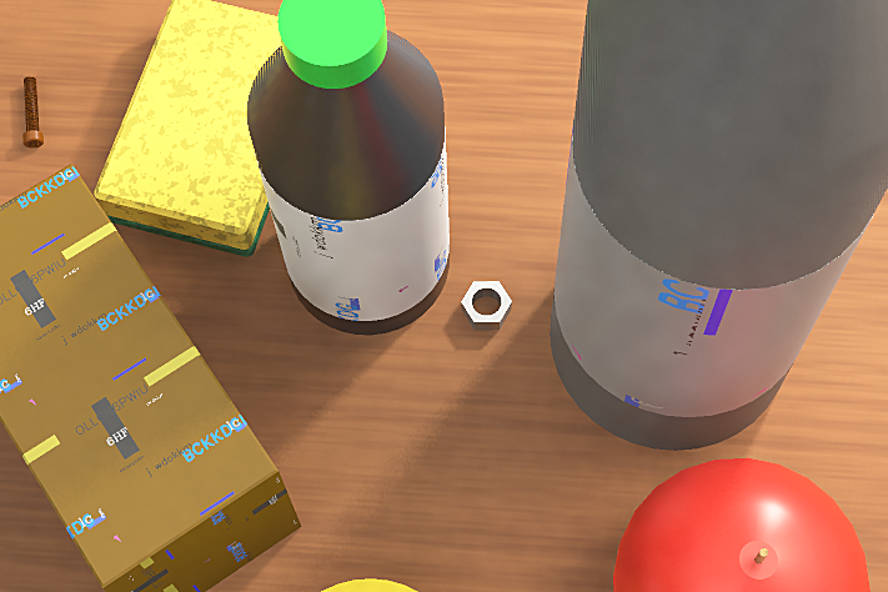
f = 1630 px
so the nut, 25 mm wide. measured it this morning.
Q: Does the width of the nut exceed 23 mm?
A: yes
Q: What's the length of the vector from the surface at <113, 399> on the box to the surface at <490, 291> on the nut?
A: 208 mm
